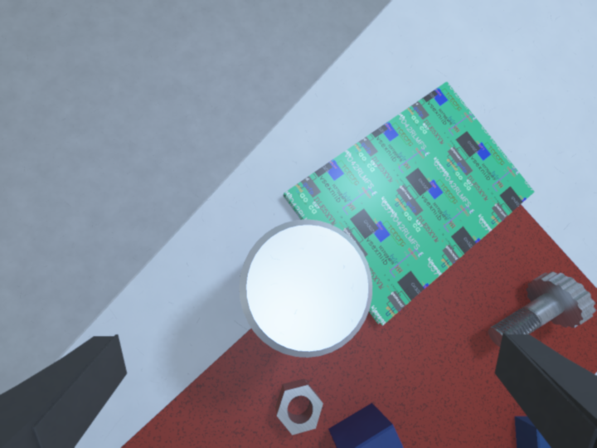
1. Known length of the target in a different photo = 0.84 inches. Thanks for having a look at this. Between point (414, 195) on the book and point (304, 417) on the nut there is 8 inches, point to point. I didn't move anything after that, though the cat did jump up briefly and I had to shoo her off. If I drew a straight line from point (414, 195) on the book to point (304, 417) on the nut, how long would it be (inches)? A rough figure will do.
8
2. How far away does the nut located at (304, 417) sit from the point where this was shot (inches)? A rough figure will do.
9
